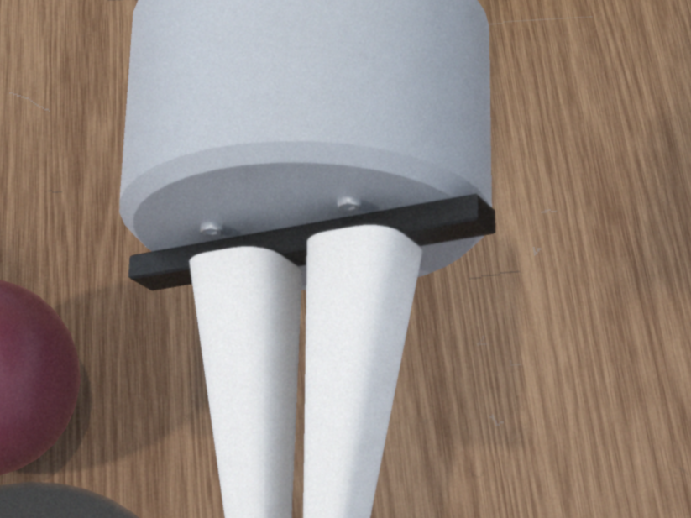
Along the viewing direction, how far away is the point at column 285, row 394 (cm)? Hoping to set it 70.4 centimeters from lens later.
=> 36.6 centimeters from the camera.
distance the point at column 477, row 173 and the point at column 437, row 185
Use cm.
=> They're about 1.3 centimeters apart.
